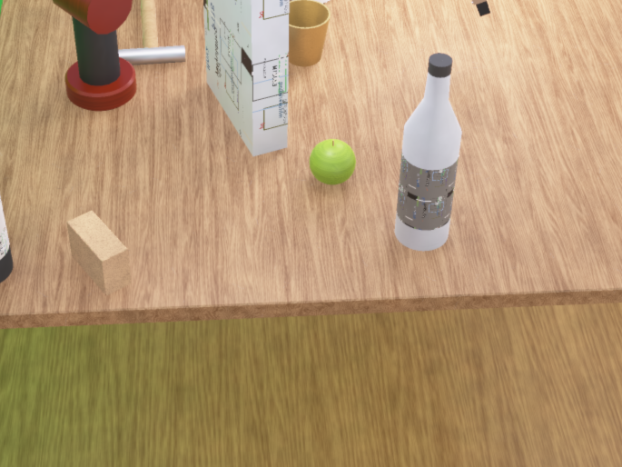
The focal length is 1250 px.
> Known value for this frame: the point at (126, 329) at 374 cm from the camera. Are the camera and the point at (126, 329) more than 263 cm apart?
Yes.
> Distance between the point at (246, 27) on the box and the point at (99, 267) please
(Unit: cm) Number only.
51
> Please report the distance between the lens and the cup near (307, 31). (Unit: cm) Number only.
259
